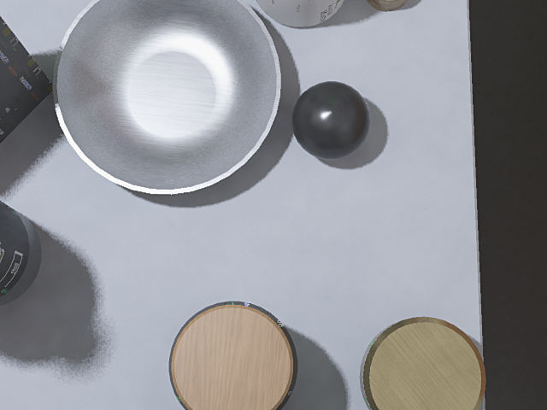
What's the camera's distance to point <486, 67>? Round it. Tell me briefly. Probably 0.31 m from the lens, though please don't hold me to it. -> 1.59 m, roughly.
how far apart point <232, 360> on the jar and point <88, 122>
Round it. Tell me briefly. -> Somewhere around 0.22 m.
